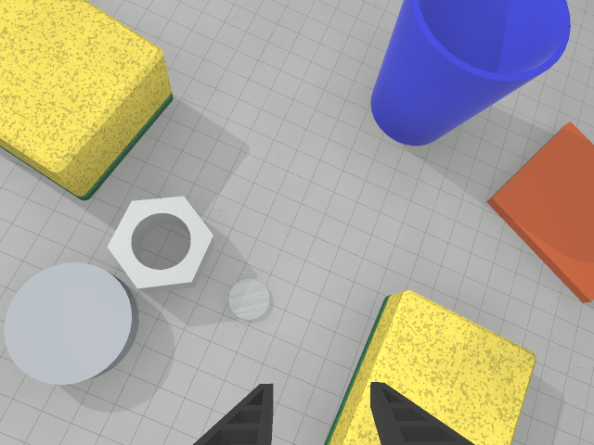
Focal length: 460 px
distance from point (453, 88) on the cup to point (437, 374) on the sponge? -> Just about 4.6 inches.
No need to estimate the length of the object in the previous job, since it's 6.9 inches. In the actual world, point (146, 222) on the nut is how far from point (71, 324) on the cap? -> 2 inches or so.
